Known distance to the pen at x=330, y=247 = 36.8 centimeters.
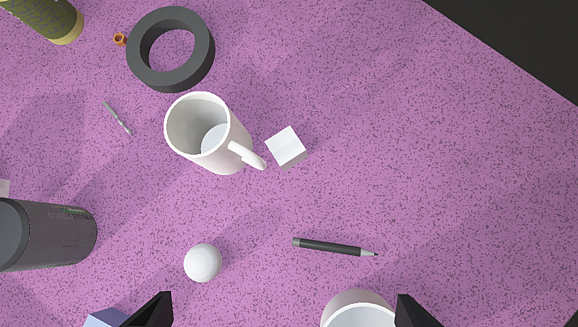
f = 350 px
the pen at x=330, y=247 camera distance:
36.8 centimeters
